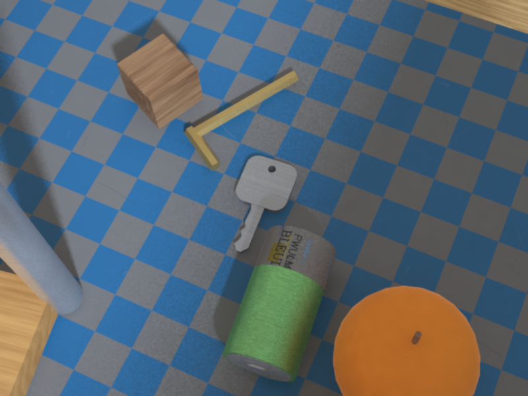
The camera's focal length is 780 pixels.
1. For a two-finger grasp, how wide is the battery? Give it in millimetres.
about 32 mm
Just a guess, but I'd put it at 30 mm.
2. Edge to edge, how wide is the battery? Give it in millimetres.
about 32 mm
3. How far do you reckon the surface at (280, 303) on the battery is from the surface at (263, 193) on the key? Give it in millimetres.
about 73 mm
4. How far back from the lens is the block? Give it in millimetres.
about 384 mm
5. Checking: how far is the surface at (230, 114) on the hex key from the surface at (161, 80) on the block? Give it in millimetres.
about 40 mm
